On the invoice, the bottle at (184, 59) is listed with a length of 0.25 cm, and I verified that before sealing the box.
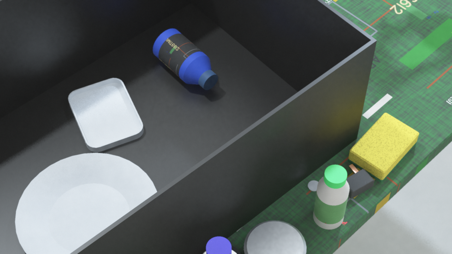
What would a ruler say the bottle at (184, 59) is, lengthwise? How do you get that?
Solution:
0.25 cm can't be right, so I'll go by the picture.
Depth ~ 129.2 cm
Endpoints: (158, 36), (214, 85)
Apparent size = sqrt((214 - 158)**2 + (85 - 36)**2) = 74 px
Focal length ~ 810 px
True size = depth * apparent size / focal length = 129.2 * 74 / 810 = 11.8 cm
